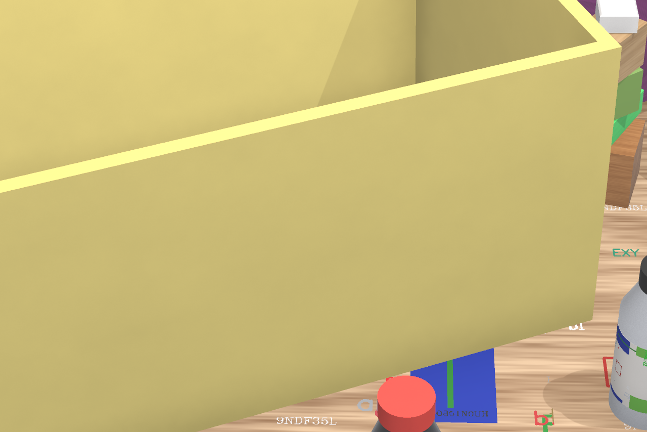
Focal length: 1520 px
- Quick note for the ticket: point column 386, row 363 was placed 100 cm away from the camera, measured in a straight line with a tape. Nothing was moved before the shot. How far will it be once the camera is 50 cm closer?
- 50 cm.
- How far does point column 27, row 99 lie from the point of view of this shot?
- 113 cm.
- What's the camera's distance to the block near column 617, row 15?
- 105.3 cm.
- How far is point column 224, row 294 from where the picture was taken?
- 91.4 cm.
